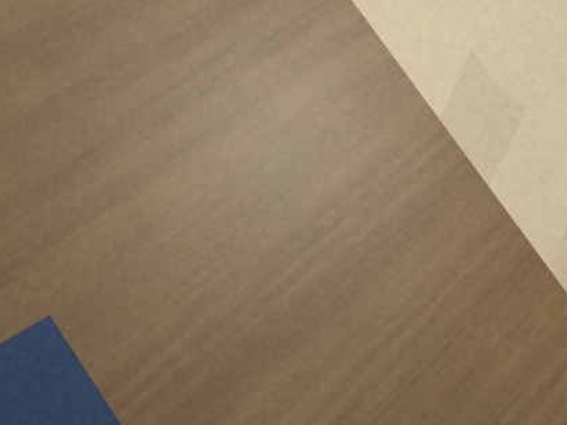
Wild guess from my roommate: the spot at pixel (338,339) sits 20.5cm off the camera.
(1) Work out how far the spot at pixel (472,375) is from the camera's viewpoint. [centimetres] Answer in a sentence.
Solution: The z-distance from the camera to the spot at pixel (472,375) is 22.6cm.
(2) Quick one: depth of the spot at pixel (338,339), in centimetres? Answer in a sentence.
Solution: Along the camera's viewing axis, the spot at pixel (338,339) is 21.6cm out.
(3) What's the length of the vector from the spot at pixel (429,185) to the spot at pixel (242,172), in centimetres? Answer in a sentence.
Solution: The segment joining the spot at pixel (429,185) and the spot at pixel (242,172) has a length of 7.5cm.
